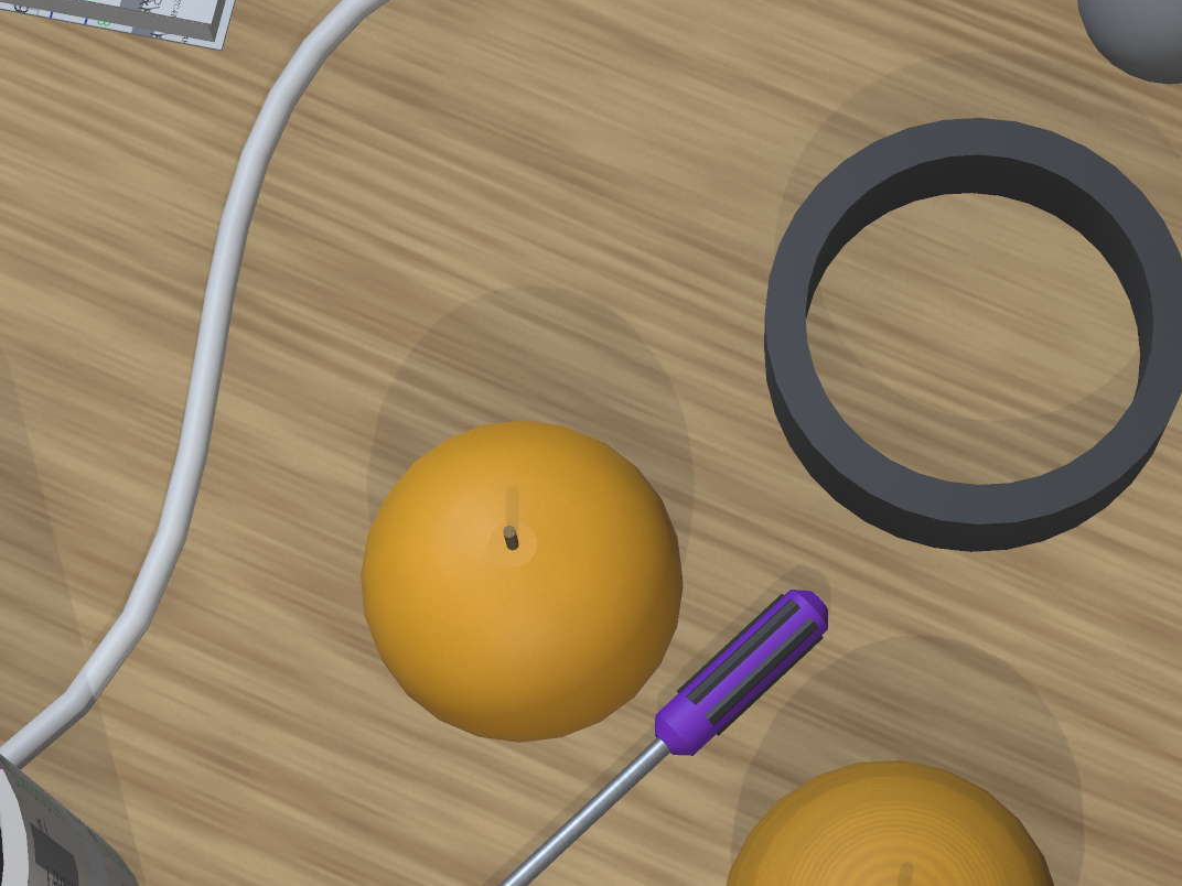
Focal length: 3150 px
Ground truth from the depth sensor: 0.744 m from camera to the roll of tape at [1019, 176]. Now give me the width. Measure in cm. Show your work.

Depth = 74.4 cm (from the question)
Endpoints: (779, 243), (1167, 424)
Size in pixels = sqrt((1167 - 779)^2 + (424 - 243)^2) = 428 px
True size = depth * size in pixels / focal length = 74.4 * 428 / 3150 = 10.1 cm
